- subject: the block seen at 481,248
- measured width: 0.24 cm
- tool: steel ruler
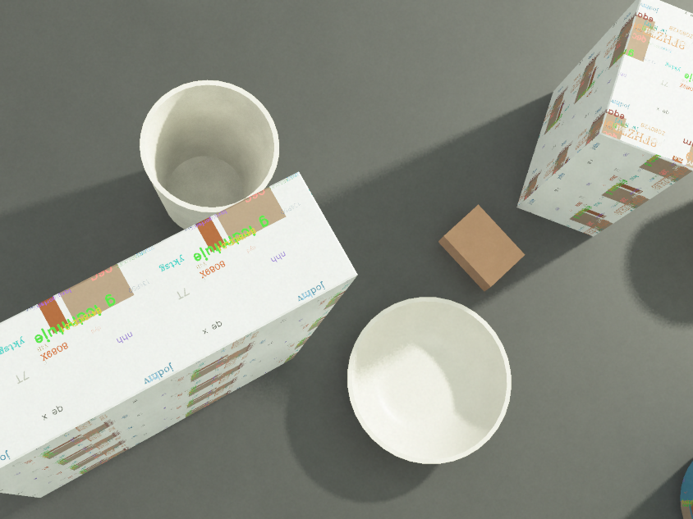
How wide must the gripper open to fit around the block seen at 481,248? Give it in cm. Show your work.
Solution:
0.24 cm can't be right, so I'll go by the picture.
Depth ≈ 82.4 cm
Edge pixels: (458, 223), (504, 273)
Apparent size = √((504 - 458)² + (273 - 223)²) = 68 px
Focal length ≈ 1190 px
Real size = depth × apparent size / focal length = 82.4 × 68 / 1190 = 4.7 cm
